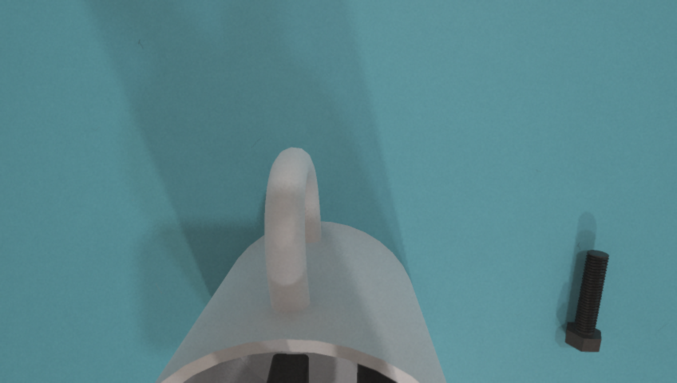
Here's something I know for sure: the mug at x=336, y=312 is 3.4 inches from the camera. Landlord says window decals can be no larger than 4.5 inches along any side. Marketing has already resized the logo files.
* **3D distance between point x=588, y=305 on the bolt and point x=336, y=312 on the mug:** 4.3 inches
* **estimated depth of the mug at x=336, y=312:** 3.4 inches
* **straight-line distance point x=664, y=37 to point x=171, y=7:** 6.4 inches
